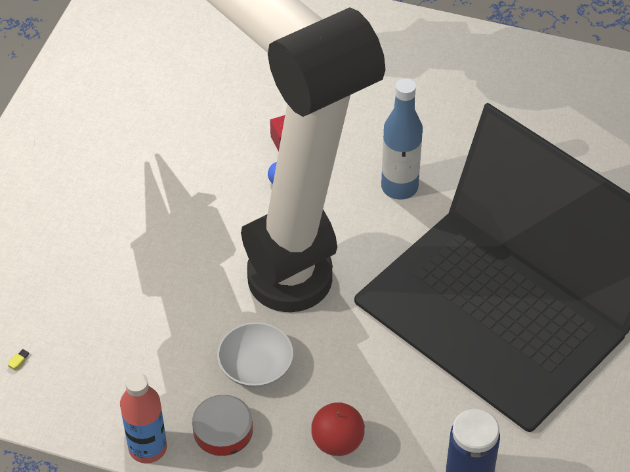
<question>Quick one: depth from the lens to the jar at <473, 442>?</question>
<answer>6.8 feet</answer>
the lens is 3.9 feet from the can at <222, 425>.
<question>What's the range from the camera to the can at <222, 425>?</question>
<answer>3.9 feet</answer>
